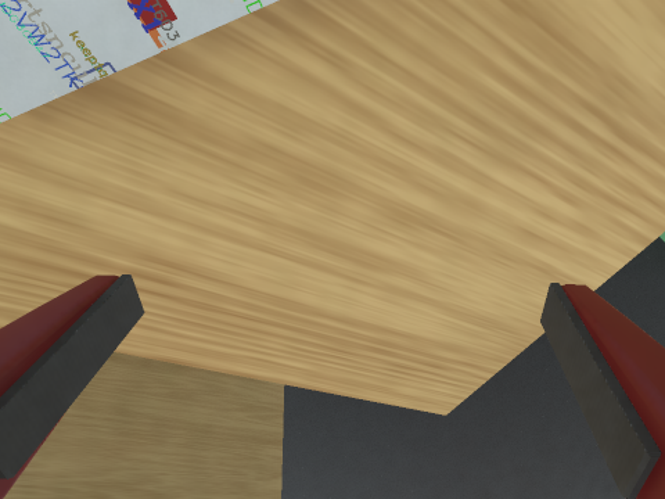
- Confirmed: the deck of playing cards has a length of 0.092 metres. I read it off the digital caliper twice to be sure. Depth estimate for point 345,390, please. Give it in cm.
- 23 centimetres
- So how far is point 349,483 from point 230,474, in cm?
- 240.9 centimetres
